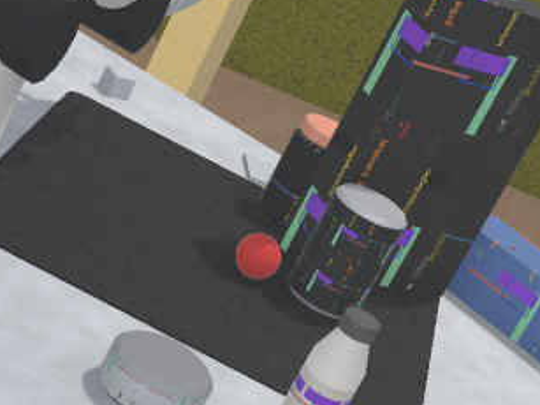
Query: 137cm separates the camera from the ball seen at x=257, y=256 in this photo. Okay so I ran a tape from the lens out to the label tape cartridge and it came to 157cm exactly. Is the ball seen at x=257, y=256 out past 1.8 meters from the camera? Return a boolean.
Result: False
